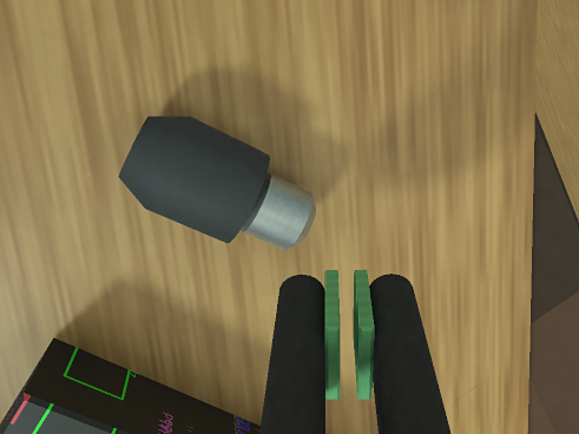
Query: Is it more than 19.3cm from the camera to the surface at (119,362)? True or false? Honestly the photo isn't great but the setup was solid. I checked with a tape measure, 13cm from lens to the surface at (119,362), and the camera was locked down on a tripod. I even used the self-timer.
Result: False.
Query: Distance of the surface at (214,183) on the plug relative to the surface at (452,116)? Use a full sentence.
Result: The vector from the surface at (214,183) on the plug to the surface at (452,116) has a length of 6.2cm.
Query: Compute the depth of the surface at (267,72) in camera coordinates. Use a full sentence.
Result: The distance from the camera to the surface at (267,72) is 11.7cm.
